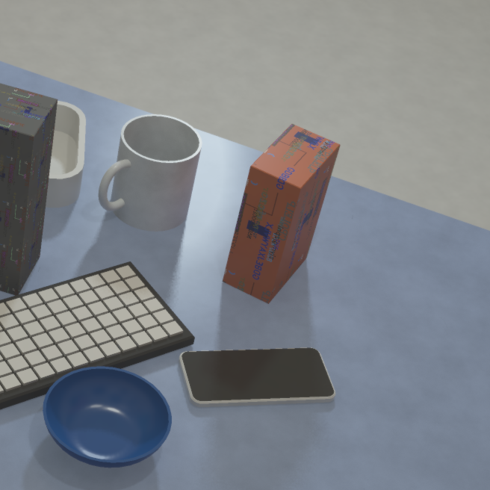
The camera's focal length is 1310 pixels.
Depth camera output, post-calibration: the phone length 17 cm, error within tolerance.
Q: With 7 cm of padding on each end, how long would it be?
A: It works out to 31 cm.
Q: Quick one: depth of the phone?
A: That's 148 cm.
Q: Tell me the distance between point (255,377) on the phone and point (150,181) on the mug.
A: Straight line: 29 cm.
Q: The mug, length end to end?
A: It's 15 cm long.
